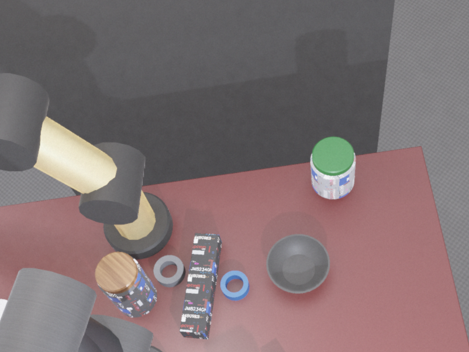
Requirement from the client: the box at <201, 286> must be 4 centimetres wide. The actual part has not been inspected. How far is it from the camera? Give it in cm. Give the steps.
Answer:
Physical size ≈ 5.0 cm
Opposite edges: (187, 283), (215, 287)
Size in the image = √((215 − 187)² + (287 − 283)²) = 28 px
Focal length ≈ 690 px
Distance from the camera = focal length × physical size / size in the image = 690 × 5.0 / 28 = 123.2 cm
